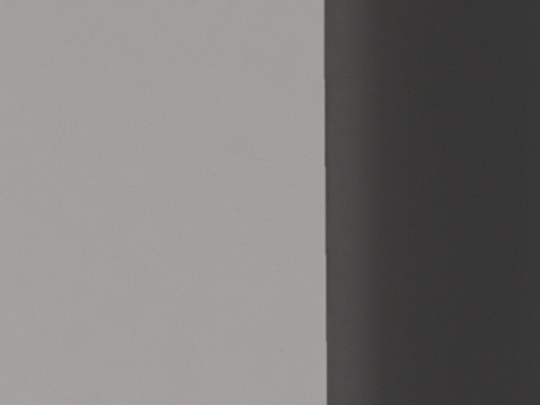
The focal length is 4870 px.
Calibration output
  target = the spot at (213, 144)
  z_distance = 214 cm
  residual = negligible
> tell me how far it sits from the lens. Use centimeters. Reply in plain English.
The camera sees the spot at (213, 144) at a depth of 214 cm.
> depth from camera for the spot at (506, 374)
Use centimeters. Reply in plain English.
The spot at (506, 374) sits 34.2 cm from the camera.
